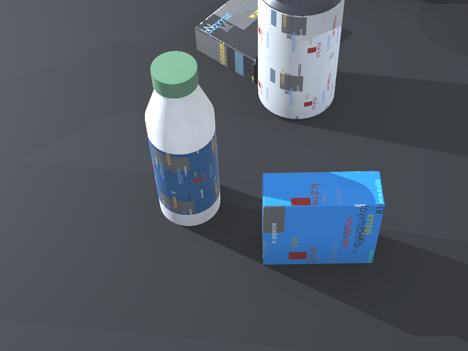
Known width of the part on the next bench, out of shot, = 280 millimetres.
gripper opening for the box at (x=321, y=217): 81 millimetres
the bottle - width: 46 millimetres
